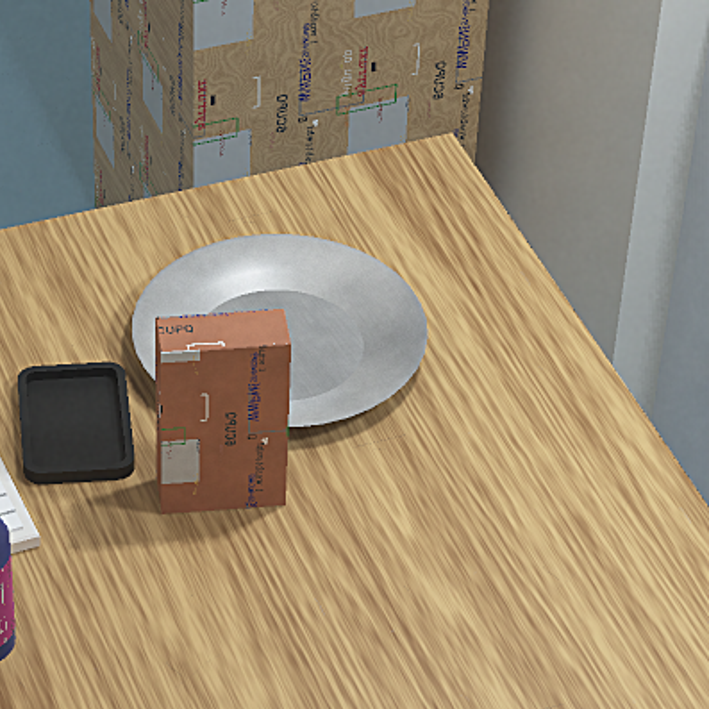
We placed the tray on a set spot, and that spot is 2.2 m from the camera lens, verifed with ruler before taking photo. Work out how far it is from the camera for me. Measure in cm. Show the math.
Distance = 220.0 cm, as given
So the depth is 220.0 cm.
